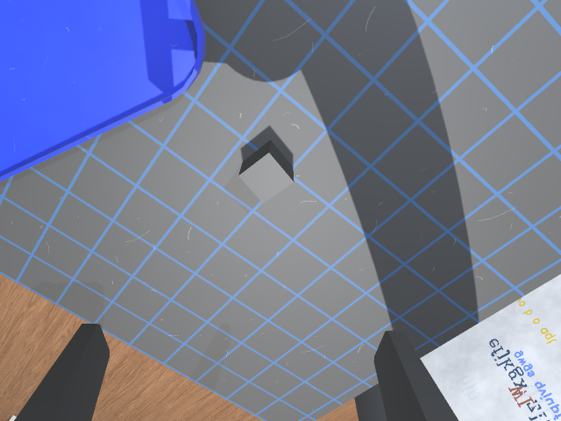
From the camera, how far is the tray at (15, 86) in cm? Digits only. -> 20.8
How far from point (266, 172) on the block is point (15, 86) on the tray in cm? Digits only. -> 16.5
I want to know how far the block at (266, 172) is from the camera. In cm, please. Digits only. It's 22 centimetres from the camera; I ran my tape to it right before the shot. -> 22
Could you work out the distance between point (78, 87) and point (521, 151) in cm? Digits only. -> 28.2
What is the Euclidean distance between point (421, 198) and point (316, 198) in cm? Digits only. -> 7.1
